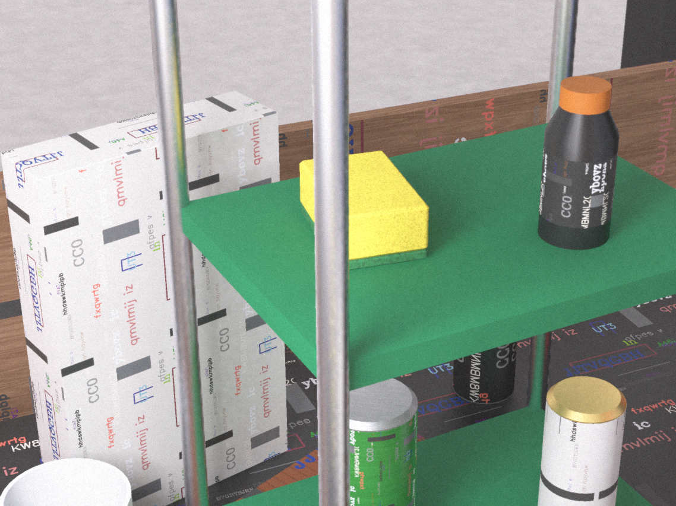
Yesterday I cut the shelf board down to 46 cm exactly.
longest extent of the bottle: 10.5 cm
